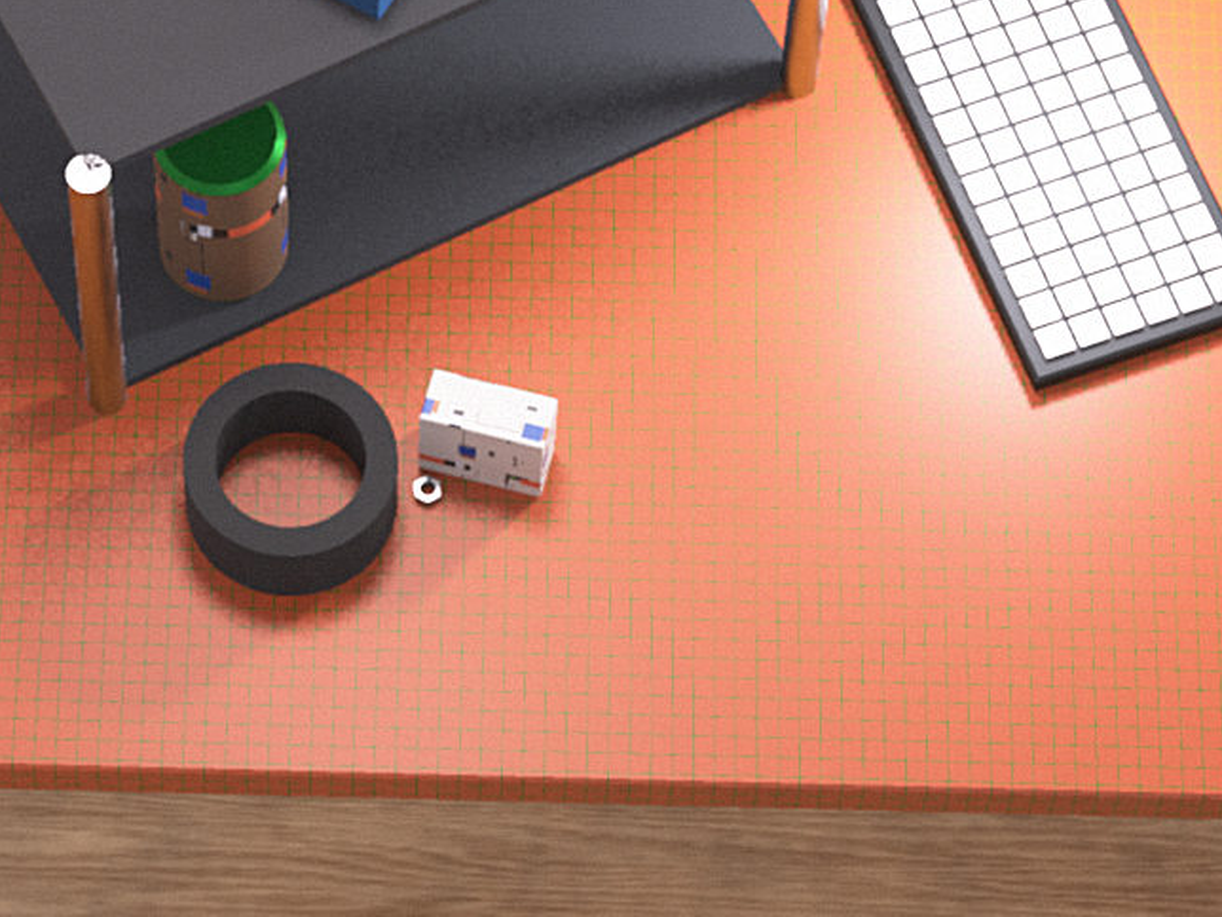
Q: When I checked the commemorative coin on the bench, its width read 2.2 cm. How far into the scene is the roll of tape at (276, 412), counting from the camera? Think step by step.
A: Real size ≈ 10.6 cm
Endpoints: (185, 479), (397, 479)
Apparent size = 397 − 185 = 212 px
Focal length ≈ 5970 px
Distance from the camera = focal length × real size ÷ apparent size = 5970 × 10.6 ÷ 212 = 298.5 cm
